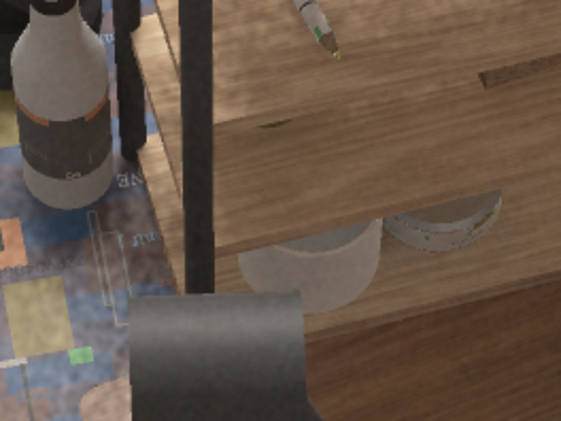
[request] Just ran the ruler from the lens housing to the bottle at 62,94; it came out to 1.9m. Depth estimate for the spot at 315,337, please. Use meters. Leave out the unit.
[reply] 2
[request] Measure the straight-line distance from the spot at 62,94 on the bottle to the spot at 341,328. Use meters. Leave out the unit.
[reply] 0.2
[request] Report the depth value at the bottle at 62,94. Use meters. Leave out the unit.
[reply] 1.9
